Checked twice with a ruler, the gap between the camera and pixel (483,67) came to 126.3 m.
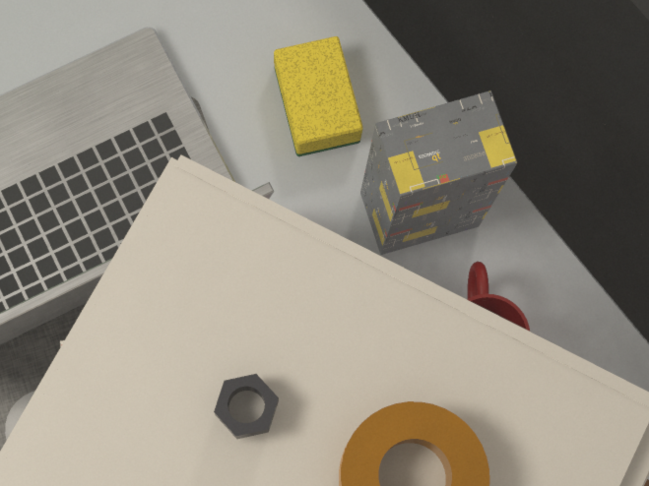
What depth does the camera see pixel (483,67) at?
Roughly 126.3 centimeters. The 126.3 m figure must have the wrong number or unit.
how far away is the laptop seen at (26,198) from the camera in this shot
~103.6 centimeters
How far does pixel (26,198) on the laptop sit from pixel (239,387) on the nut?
~58.5 centimeters
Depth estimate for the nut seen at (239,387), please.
~51 centimeters
